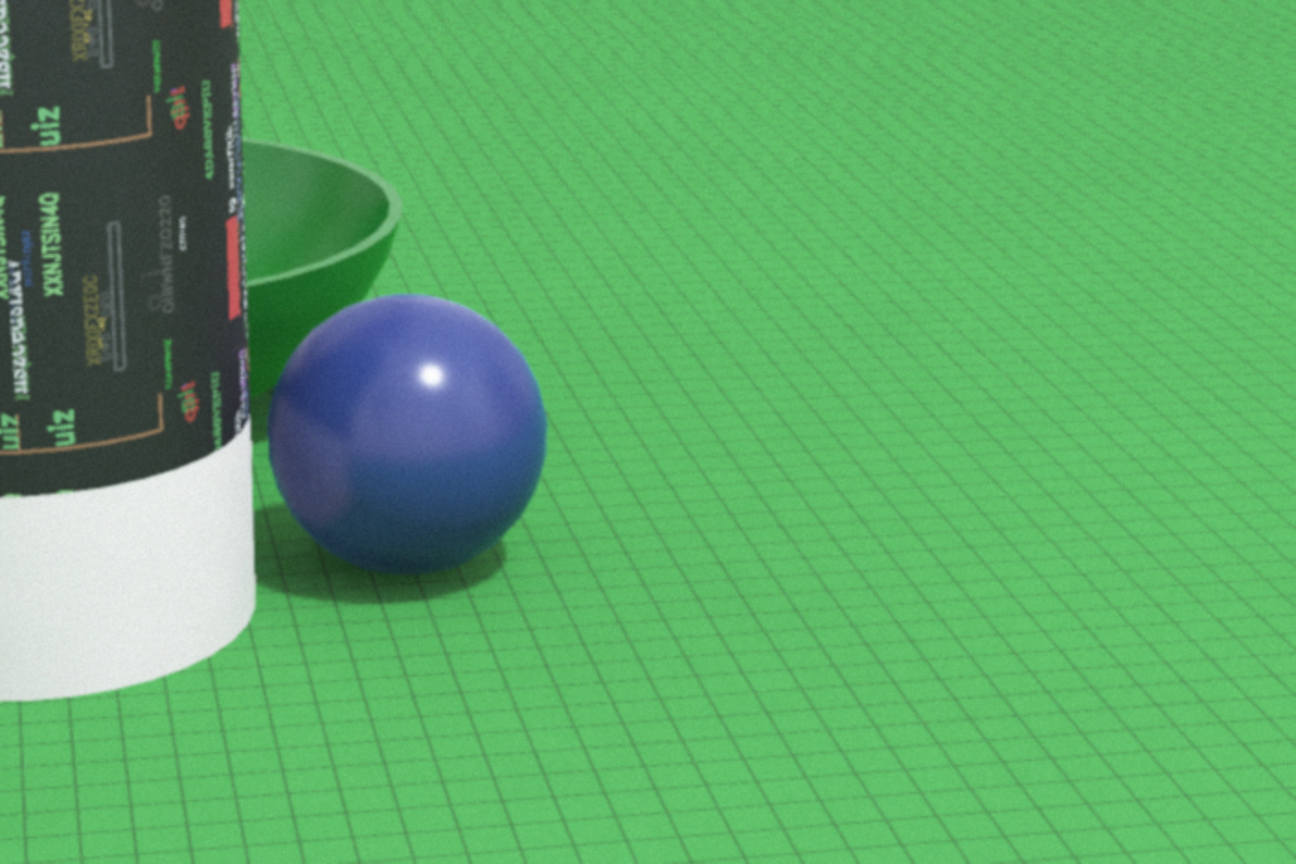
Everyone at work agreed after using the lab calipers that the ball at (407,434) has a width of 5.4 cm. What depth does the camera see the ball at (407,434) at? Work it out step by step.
True size = 5.4 cm (as stated)
Opposite edges: (308, 532), (504, 336)
Apparent size = √((504 − 308)² + (532 − 336)²) = 277 px
Focal length ≈ 2920 px
Distance = focal length × true size / apparent size = 2920 × 5.4 / 277 = 56.9 cm
